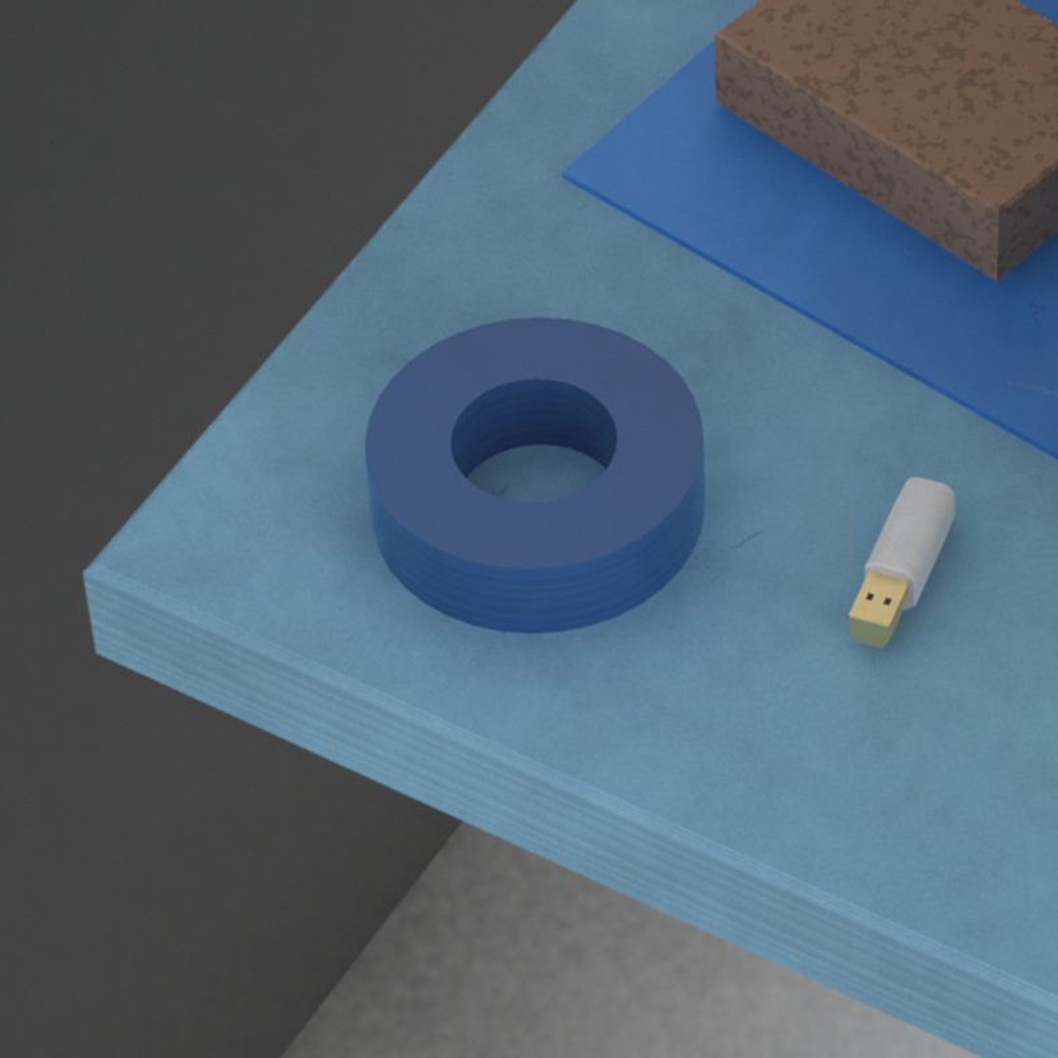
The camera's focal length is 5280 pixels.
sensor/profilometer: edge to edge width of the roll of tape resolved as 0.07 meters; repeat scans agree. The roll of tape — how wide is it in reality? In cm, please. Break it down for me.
True size = 7.0 cm (your figure)
Answer: 7.0 cm
